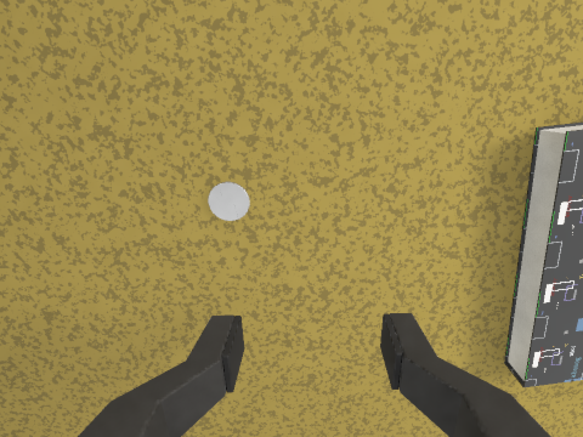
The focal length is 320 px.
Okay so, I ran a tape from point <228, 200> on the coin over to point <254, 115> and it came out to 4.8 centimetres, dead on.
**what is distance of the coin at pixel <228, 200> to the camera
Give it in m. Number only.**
0.184

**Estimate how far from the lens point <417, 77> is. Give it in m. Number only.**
0.16

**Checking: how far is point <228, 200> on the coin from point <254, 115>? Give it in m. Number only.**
0.048

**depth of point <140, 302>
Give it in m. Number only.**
0.21

